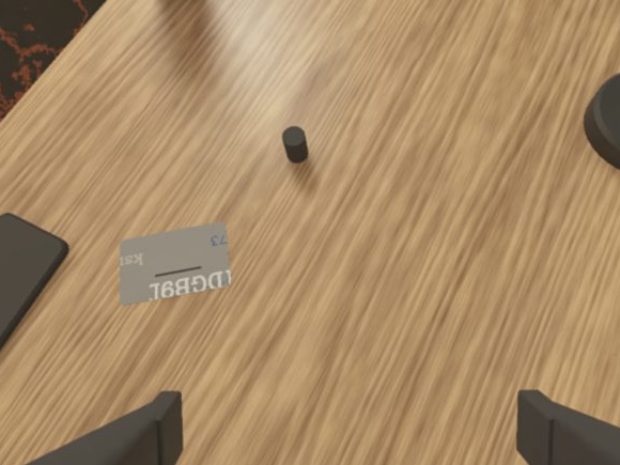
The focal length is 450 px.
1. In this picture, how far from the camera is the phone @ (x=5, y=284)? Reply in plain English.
34.7 cm from the camera.
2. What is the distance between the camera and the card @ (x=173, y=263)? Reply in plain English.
I'd estimate 34.8 cm.
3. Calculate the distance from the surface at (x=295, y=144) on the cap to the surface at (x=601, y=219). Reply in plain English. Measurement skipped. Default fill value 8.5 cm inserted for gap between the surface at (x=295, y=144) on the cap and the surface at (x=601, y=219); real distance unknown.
Somewhere around 23.1 cm.
